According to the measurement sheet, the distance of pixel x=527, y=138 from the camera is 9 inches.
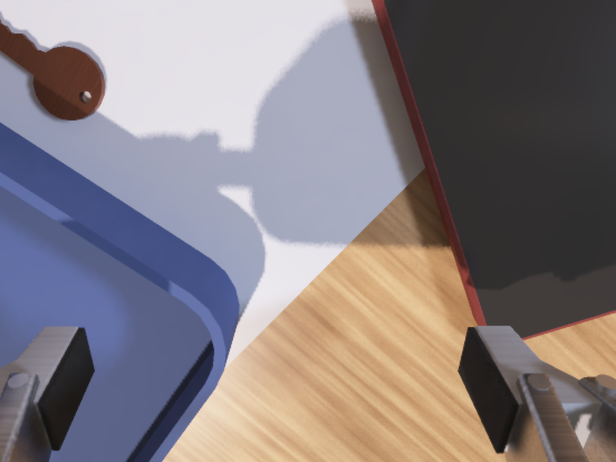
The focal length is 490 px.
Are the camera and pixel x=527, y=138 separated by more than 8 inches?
yes
